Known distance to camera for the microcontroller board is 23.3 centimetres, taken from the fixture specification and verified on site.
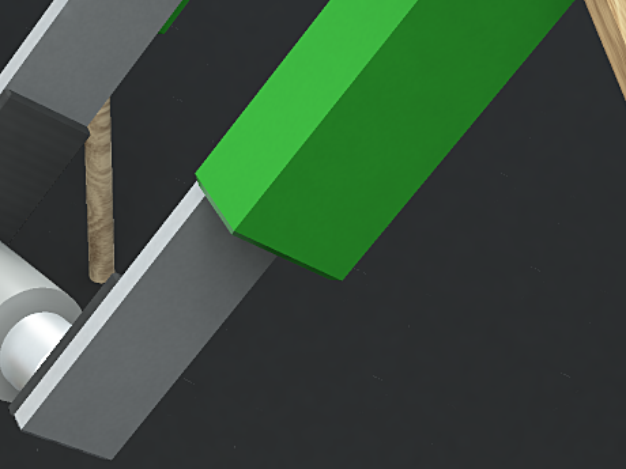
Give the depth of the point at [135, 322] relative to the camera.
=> 27.1 centimetres
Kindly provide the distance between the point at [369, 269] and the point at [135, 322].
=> 193.5 centimetres
